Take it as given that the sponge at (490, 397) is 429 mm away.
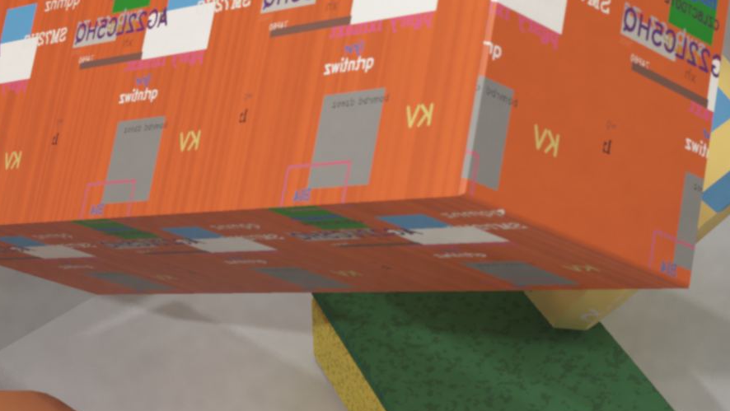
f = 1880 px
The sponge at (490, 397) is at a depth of 429 mm.
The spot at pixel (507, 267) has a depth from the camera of 340 mm.
